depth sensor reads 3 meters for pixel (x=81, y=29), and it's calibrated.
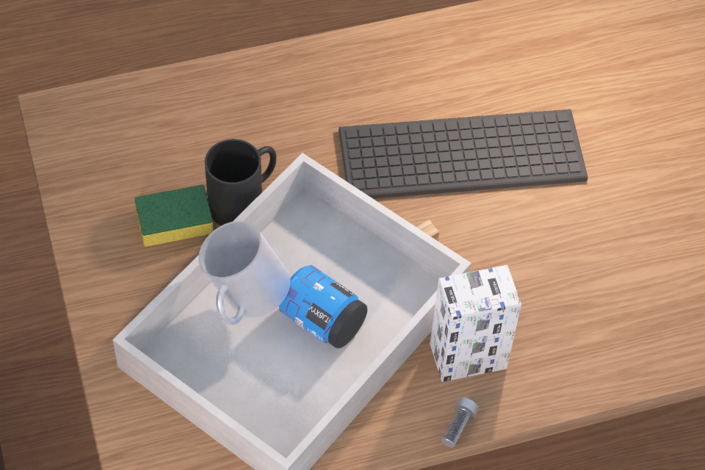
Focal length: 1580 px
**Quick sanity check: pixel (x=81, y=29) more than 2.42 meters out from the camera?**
yes

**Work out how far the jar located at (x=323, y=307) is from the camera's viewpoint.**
1.85 meters

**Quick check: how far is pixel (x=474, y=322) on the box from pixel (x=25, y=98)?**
0.71 meters

